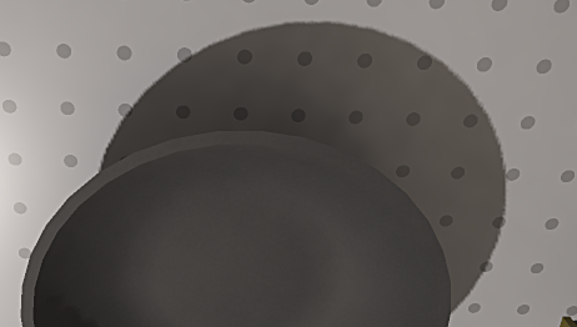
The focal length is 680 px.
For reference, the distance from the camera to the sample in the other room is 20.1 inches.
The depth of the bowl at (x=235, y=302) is 7.5 inches.
